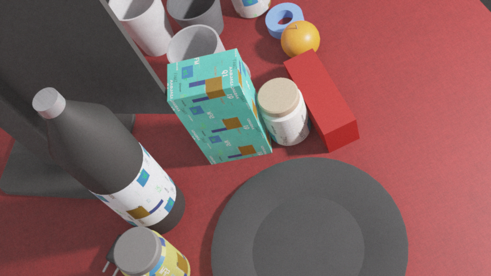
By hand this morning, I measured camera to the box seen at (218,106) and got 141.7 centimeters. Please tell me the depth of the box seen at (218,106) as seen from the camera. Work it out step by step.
Depth = 141.7 cm (as stated)
So the depth is 141.7 cm.
